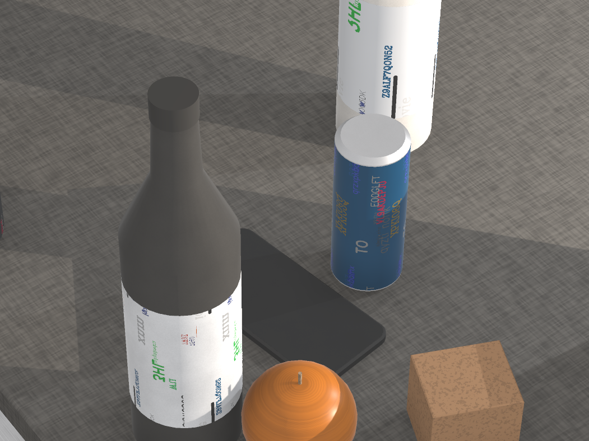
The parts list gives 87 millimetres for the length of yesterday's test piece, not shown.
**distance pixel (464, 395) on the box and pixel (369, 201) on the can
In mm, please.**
Roughly 160 millimetres in a straight line.

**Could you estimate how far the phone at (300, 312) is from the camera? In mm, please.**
Roughly 1463 millimetres.

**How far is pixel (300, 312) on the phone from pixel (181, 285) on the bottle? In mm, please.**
Straight line: 228 millimetres.

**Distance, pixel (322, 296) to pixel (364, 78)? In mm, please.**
It's about 177 millimetres.

